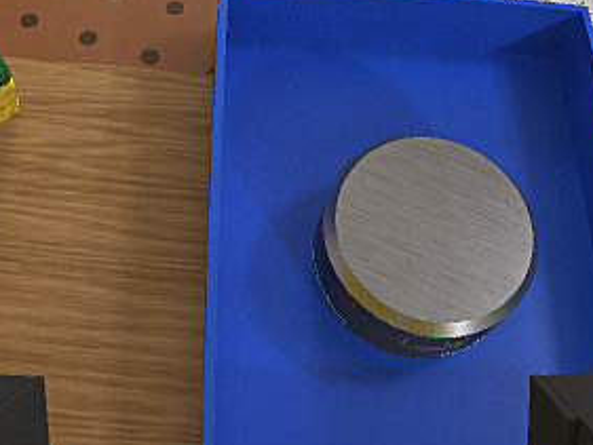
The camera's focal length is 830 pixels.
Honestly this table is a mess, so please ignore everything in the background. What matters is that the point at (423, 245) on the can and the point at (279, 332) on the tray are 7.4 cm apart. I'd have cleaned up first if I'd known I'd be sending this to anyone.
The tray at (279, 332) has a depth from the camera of 36.4 cm.
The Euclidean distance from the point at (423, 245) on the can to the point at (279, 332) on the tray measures 7.4 cm.
